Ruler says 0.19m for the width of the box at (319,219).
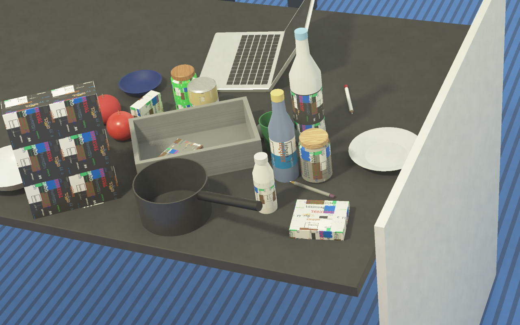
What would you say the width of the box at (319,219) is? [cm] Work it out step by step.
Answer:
Actual size = 19.0 cm (as stated)
There's nothing to calculate: the width is 19.0 cm.
